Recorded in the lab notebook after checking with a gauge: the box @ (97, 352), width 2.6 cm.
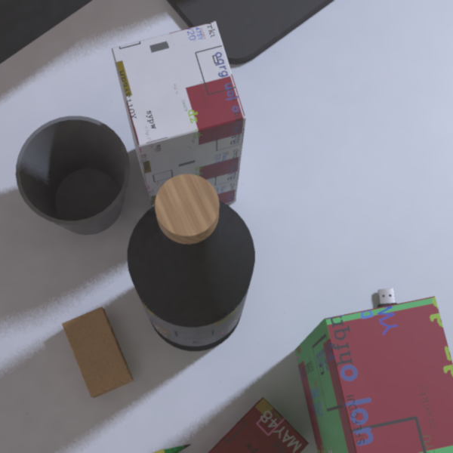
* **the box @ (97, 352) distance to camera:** 51.4 cm.
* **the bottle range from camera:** 35.9 cm.
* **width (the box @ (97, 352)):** 2.6 cm.
